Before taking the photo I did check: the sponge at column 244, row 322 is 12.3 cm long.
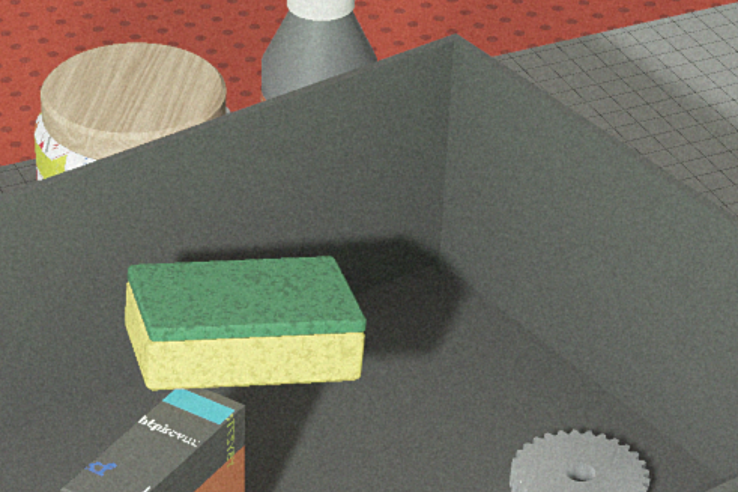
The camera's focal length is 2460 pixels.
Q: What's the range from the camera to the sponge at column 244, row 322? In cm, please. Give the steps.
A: Actual size = 12.3 cm (from the question)
Endpoints: (127, 328), (364, 318)
Apparent size = sqrt((364 - 127)^2 + (328 - 318)^2) = 237 px
Distance = focal length * actual size / apparent size = 2460 * 12.3 / 237 = 127.7 cm
